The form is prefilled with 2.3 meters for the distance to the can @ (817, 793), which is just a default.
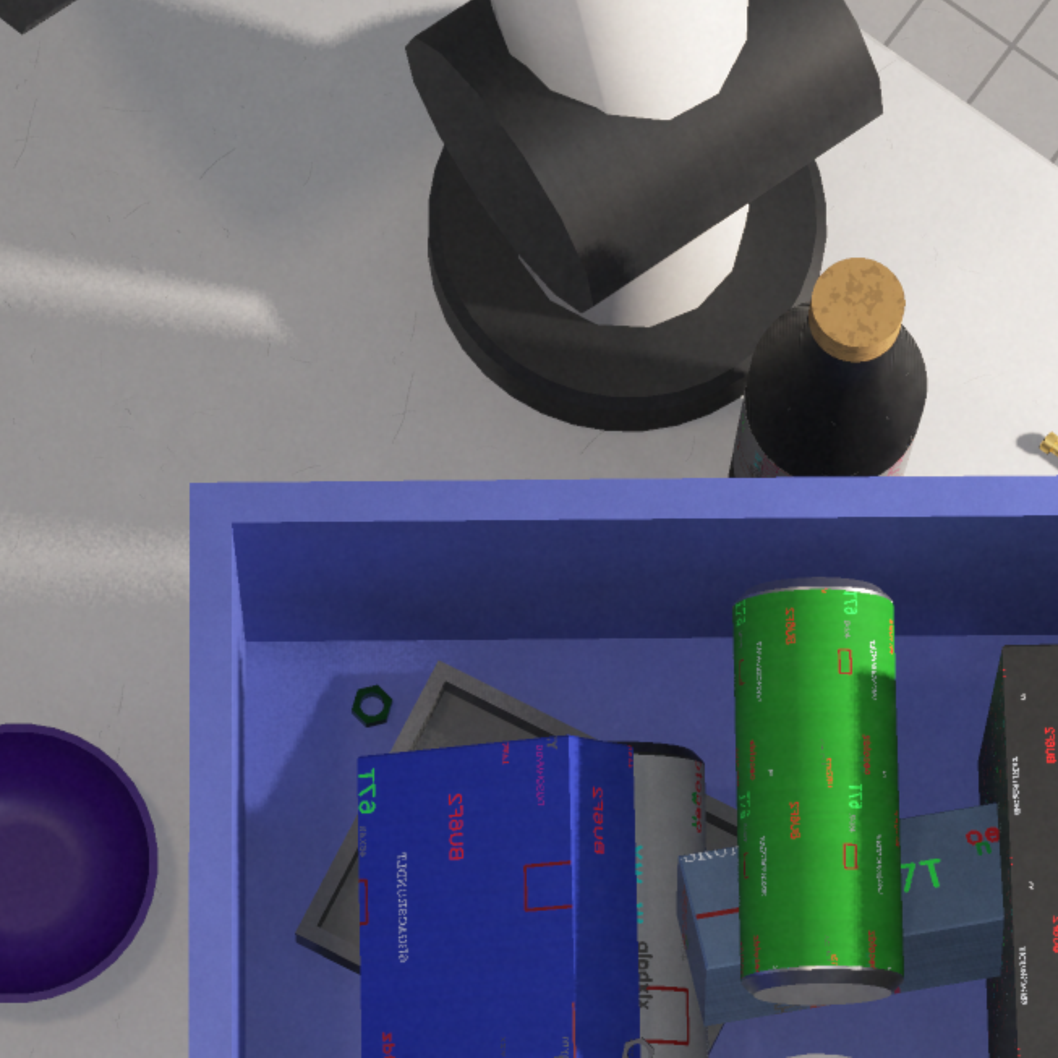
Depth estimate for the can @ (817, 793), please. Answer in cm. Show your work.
Real size ≈ 13.8 cm
Opposite edges: (813, 577), (822, 1003)
Size in pixels = √((822 − 813)² + (1003 − 577)²) = 426 px
Focal length ≈ 5830 px
Distance = focal length × real size / size in pixels = 5830 × 13.8 / 426 = 188.9 cm
